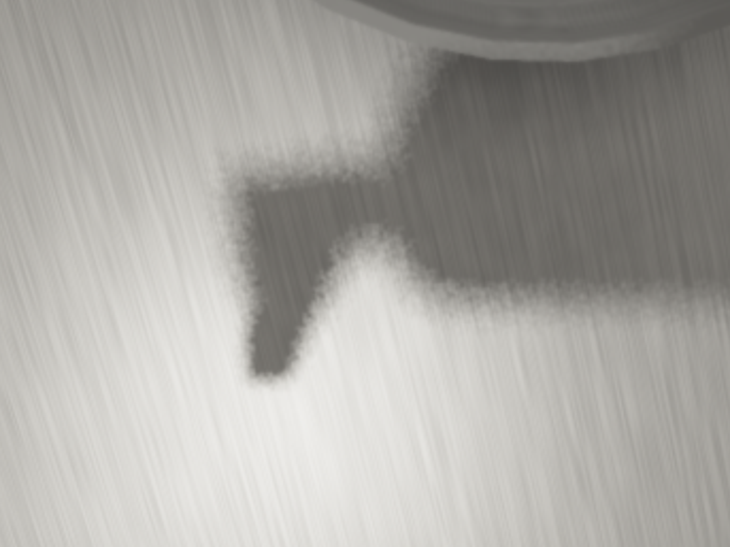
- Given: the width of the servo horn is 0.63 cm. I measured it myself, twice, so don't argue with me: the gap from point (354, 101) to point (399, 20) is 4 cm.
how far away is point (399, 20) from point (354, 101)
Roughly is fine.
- 4 cm.
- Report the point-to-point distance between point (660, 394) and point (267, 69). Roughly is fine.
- 11 cm.
